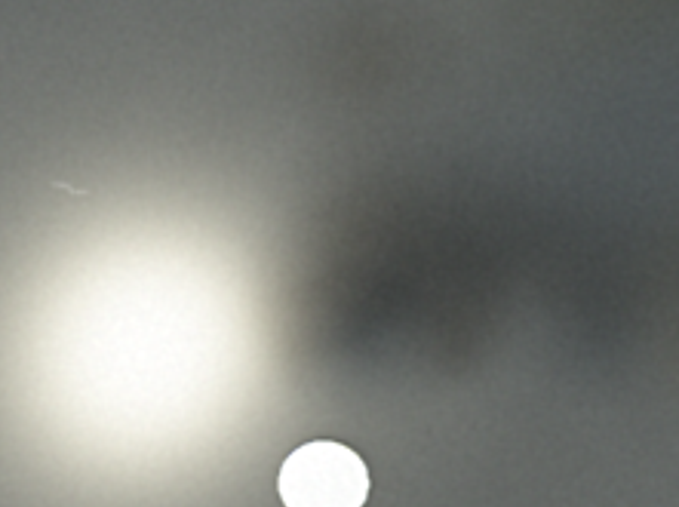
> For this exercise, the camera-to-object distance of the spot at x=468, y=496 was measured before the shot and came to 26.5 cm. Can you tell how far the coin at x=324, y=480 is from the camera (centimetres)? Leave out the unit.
26.3
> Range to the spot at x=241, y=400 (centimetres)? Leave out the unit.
26.1
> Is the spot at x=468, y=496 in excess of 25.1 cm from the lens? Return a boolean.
True
